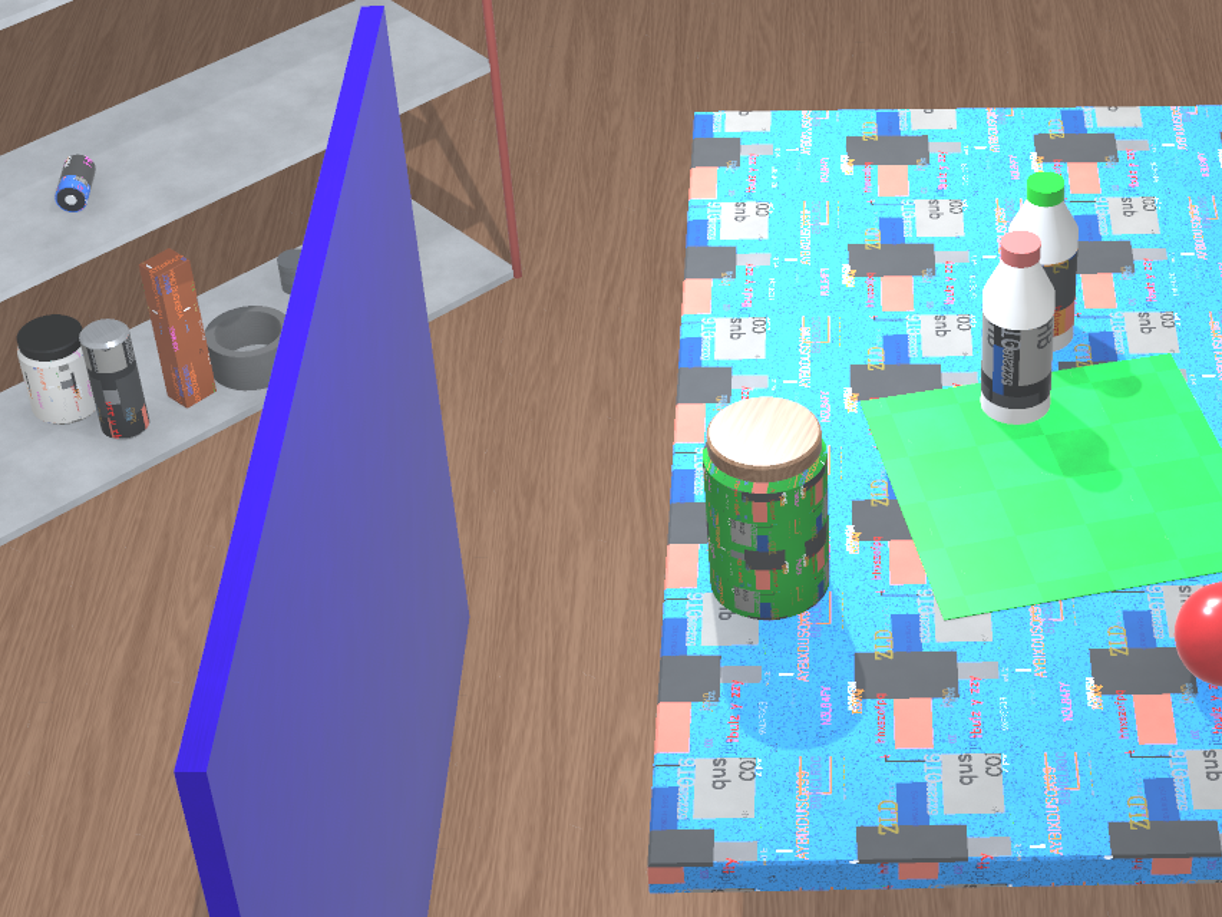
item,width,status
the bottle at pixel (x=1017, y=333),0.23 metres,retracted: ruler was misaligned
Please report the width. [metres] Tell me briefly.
0.05 metres wide.
